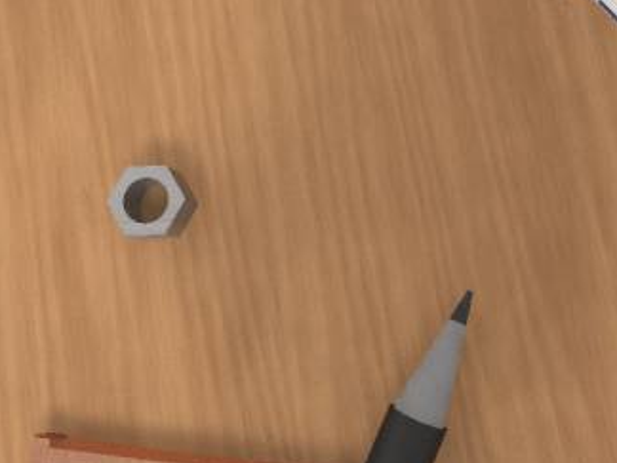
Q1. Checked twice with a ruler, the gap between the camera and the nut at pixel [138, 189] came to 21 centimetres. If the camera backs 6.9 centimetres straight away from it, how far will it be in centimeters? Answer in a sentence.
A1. Going by the figure you gave, it's 27.9 centimetres.

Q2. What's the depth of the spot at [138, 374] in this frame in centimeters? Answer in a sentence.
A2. The distance from the camera to the spot at [138, 374] is 20.8 centimetres.

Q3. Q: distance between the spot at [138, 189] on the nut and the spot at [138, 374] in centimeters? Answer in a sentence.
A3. From the spot at [138, 189] on the nut to the spot at [138, 374] it is 5.2 centimetres.

